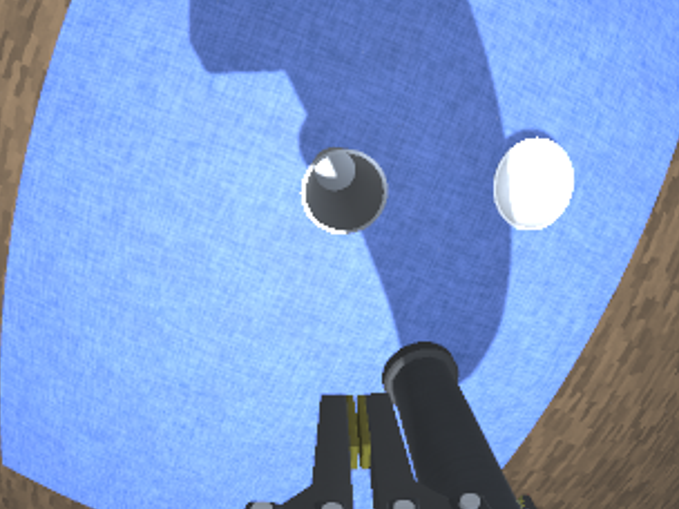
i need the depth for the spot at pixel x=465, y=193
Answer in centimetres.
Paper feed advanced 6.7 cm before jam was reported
46.4 cm.
